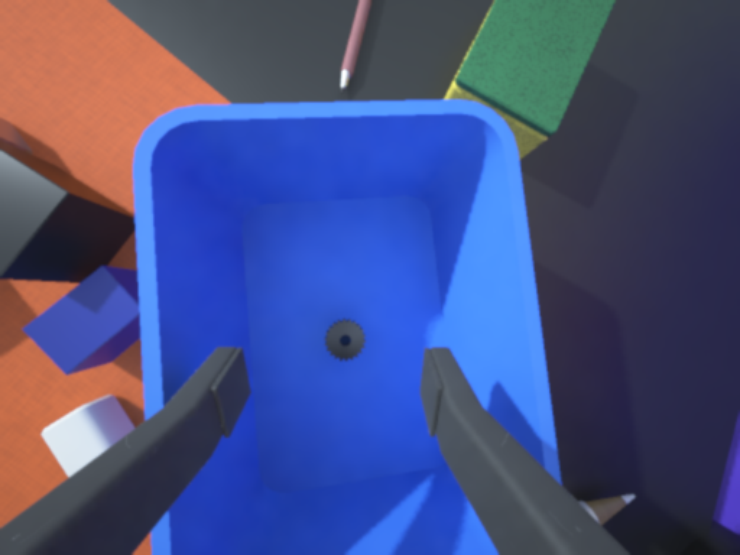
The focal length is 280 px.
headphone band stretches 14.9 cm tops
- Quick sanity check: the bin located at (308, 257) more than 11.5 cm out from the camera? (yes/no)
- yes
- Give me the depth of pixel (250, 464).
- roughly 15.5 cm
